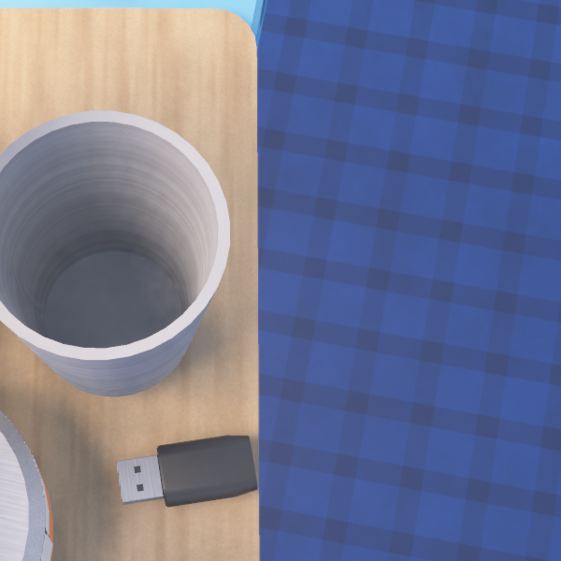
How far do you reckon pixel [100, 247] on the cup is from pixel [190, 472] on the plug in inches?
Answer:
2.8
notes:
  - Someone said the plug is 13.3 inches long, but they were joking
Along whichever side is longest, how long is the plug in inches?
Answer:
1.5
